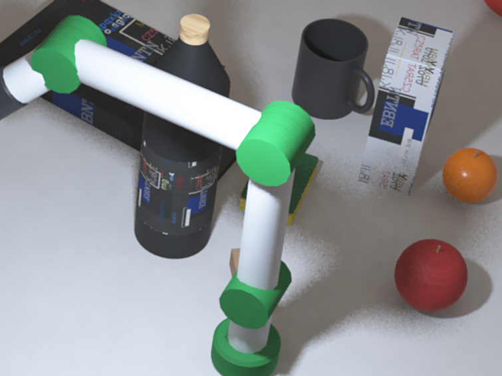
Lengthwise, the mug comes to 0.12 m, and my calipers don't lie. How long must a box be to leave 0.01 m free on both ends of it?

0.14 m.

